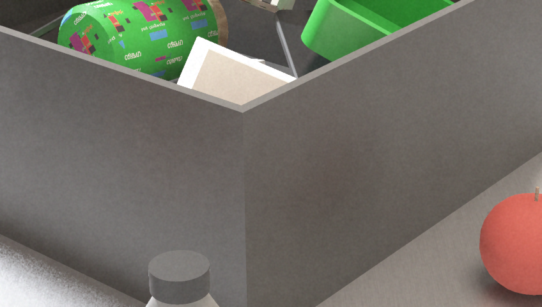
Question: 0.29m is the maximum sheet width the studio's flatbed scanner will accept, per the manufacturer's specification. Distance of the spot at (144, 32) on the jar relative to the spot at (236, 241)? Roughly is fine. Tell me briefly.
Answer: roughly 0.37m

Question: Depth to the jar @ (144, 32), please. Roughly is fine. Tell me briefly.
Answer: About 1.11m.

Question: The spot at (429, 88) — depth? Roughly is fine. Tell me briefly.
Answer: That's 0.91m.

